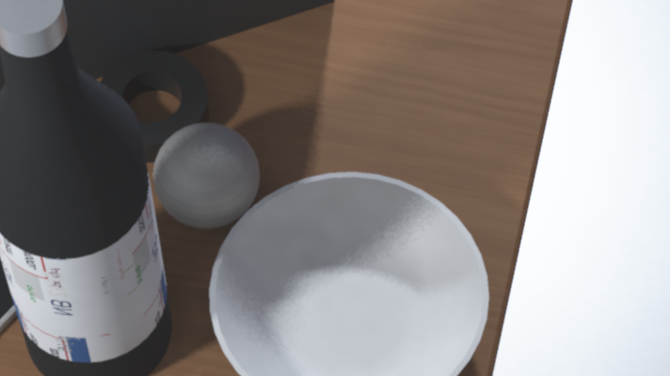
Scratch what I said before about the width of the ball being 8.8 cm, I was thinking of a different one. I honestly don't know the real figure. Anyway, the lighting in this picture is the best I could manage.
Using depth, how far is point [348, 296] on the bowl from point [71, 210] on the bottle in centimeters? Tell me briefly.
Around 22.8 cm.

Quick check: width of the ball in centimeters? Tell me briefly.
It's about 5.4 cm across.

